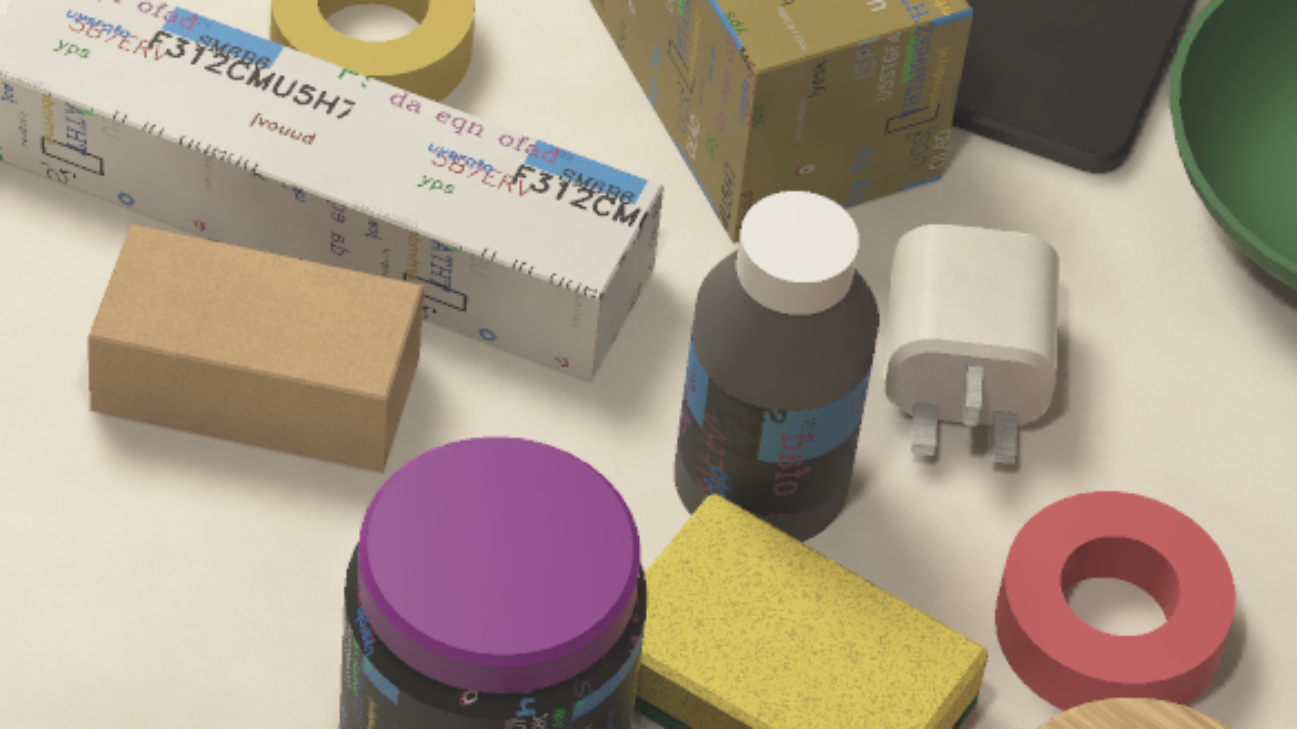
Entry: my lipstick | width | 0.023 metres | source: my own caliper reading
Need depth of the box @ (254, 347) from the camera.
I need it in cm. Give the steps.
Actual size ~ 5.0 cm
Endpoints: (234, 438), (273, 253)
Size in pixels = sqrt((273 - 234)**2 + (438 - 253)**2) = 189 px
Focal length ~ 4340 px
Distance from the camera = focal length * actual size / size in pixels = 4340 * 5.0 / 189 = 114.8 cm
